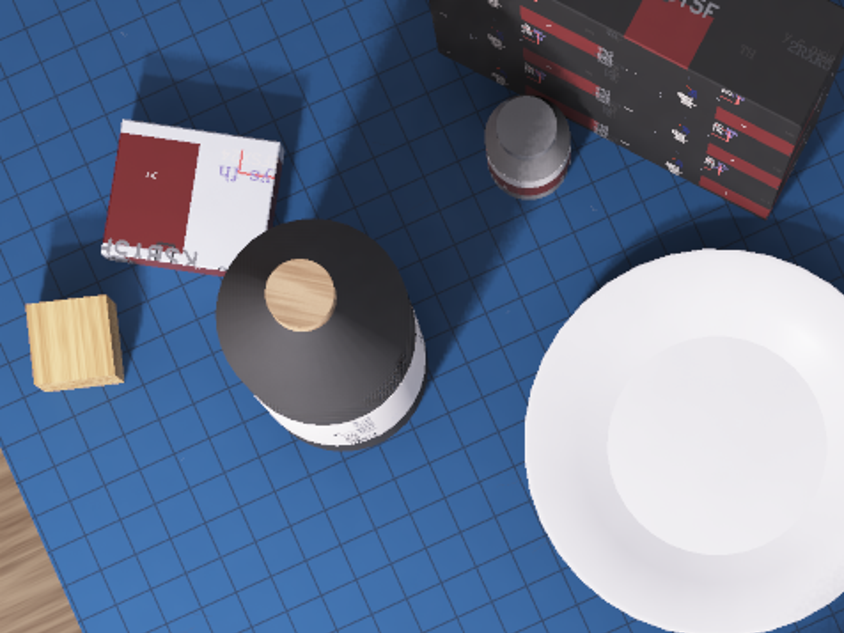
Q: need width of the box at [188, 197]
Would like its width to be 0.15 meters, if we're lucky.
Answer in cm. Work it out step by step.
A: Distance from the camera ≈ 187.5 cm
Edge pixels: (112, 188), (273, 212)
Size in pixels = √((273 − 112)² + (212 − 188)²) = 163 px
Focal length ≈ 3670 px
Real size = distance from the camera × size in pixels ÷ focal length = 187.5 × 163 ÷ 3670 = 8.3 cm
